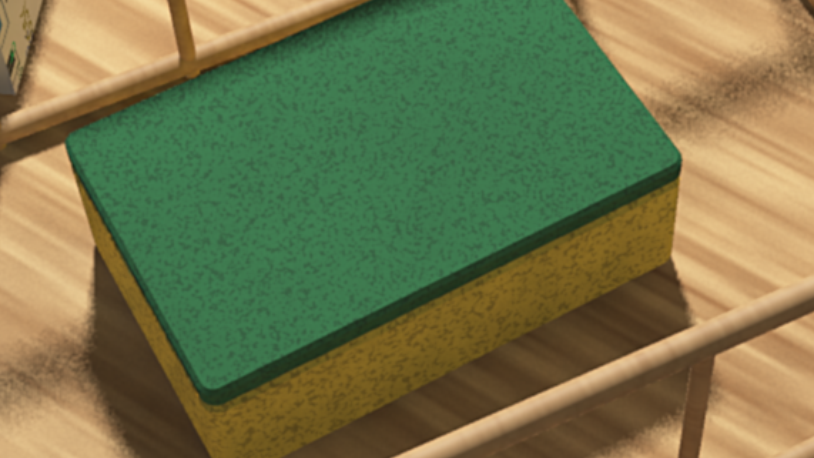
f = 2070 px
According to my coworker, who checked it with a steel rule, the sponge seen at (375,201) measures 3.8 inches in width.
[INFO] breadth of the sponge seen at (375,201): 3.8 inches
